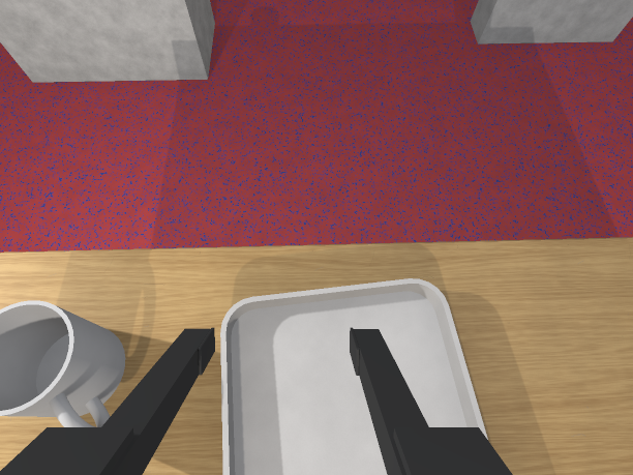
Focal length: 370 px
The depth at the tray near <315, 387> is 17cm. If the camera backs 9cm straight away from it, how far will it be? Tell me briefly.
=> That comes to 26cm.
